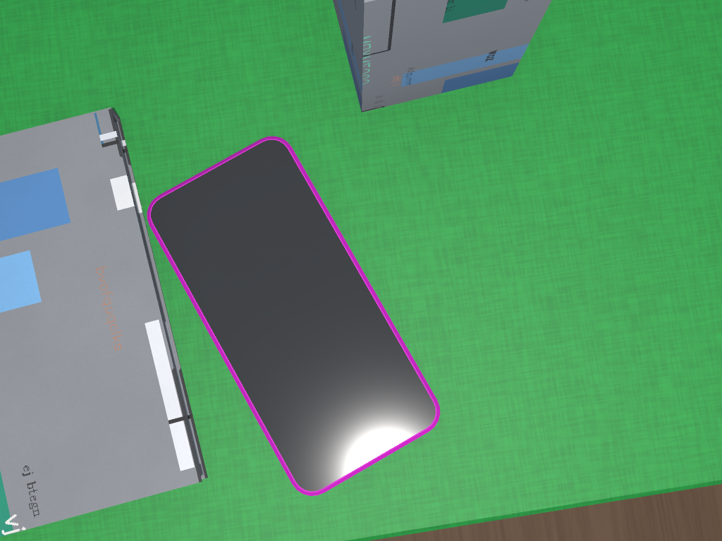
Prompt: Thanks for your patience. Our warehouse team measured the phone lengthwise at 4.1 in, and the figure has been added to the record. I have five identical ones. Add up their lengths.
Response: 20.5 in

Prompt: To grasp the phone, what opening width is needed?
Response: 2 in

